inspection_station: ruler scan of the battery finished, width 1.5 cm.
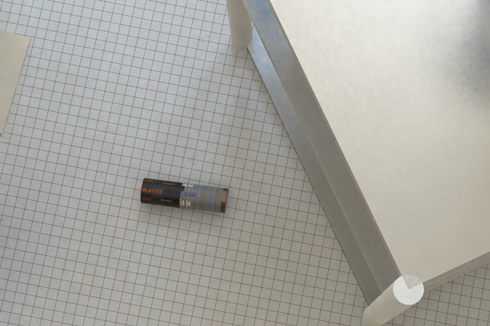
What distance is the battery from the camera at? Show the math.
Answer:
Actual span ≈ 1.5 cm (as stated)
Edge pixels: (182, 207), (185, 183)
Apparent span = √((185 - 182)² + (207 - 183)²) = 24 px
Focal length ≈ 1240 px
Depth = focal length × actual span / apparent span = 1240 × 1.5 / 24 = 77.5 cm
